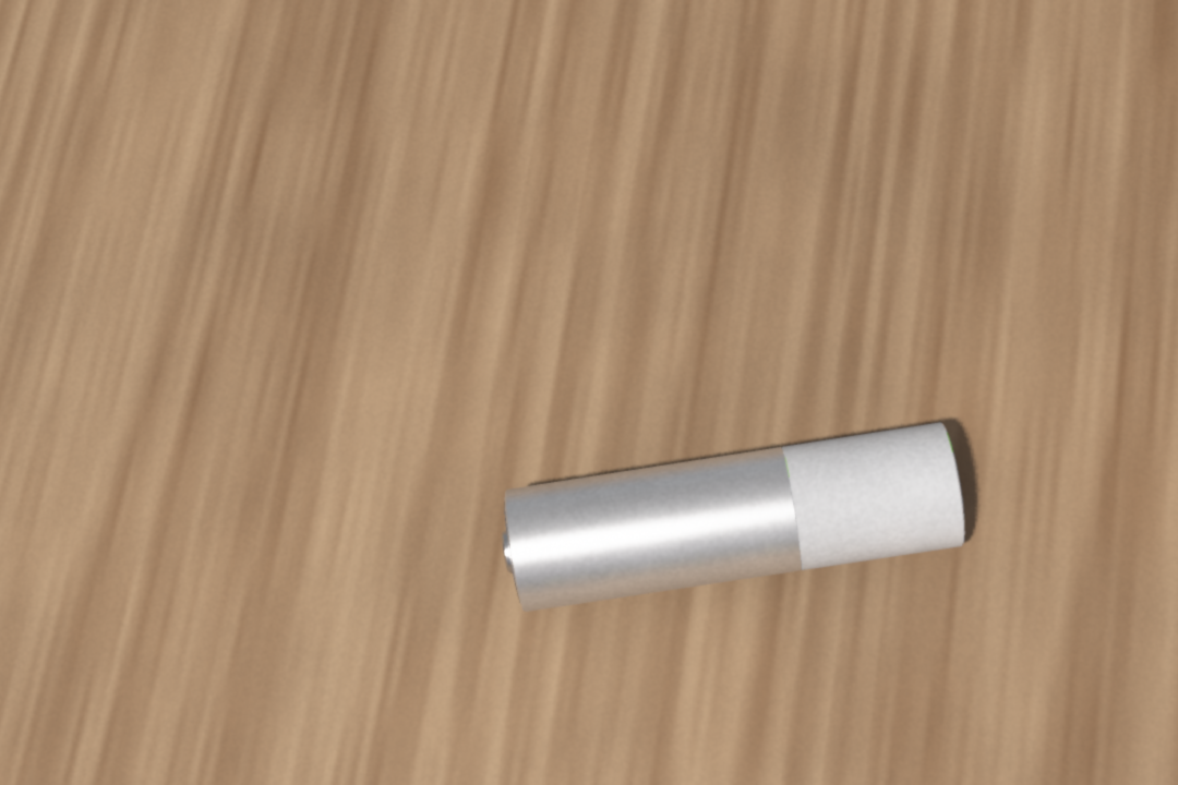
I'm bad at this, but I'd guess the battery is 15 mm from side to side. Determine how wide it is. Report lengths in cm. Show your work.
Distance ≈ 31.2 cm
Endpoints: (722, 456), (741, 579)
Apparent size = √((741 - 722)² + (579 - 456)²) = 124 px
Focal length ≈ 2160 px
Real size = distance × apparent size / focal length = 31.2 × 124 / 2160 = 1.8 cm
